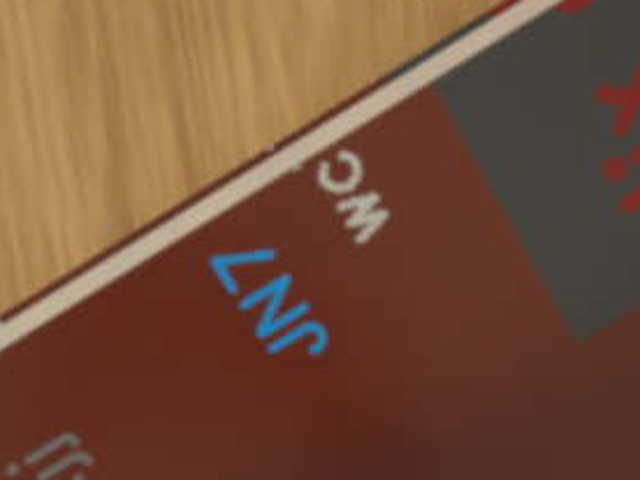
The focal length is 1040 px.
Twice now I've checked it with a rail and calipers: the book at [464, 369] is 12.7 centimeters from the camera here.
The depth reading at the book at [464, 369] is 12.7 centimeters.
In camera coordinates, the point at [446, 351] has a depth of 12.6 centimeters.
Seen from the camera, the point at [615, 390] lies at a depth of 13.1 centimeters.
